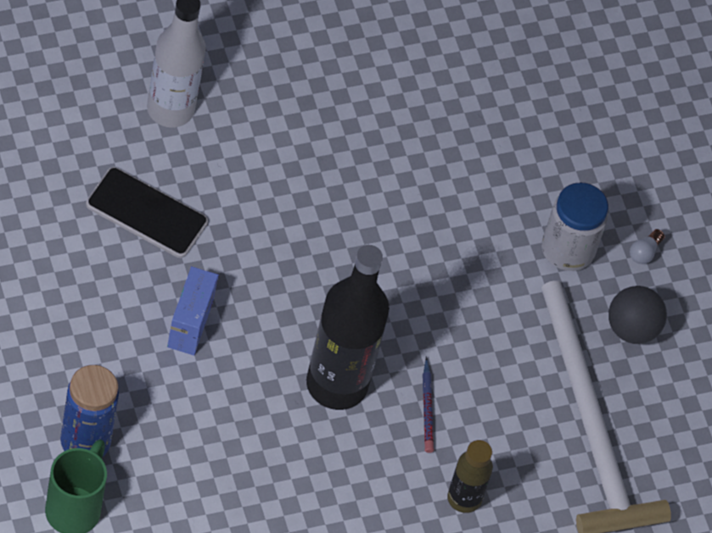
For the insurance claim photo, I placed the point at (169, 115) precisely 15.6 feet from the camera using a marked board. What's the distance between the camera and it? 15.6 feet
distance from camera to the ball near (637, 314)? 15.3 feet
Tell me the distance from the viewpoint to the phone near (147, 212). 15.4 feet
